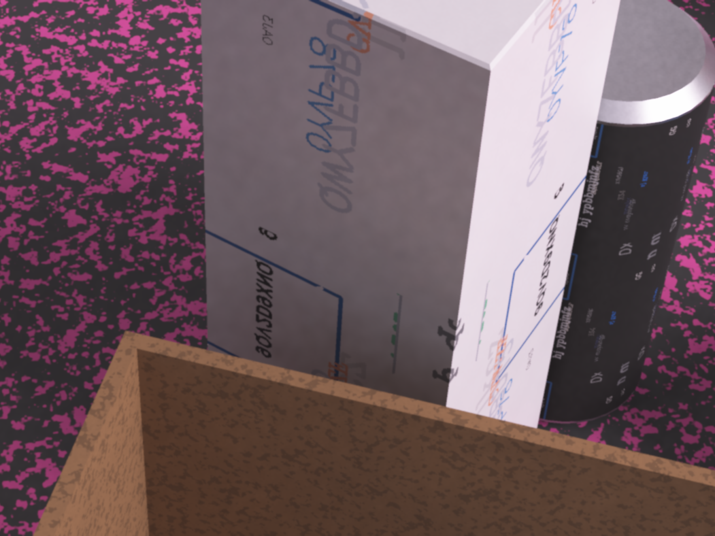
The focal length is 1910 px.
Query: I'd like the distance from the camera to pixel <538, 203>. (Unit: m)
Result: 0.462 metres
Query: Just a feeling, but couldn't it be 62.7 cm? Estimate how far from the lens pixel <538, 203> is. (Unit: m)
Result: 0.462 metres
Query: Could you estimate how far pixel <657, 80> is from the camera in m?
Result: 0.489 metres
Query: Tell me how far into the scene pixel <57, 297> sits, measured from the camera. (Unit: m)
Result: 0.607 metres
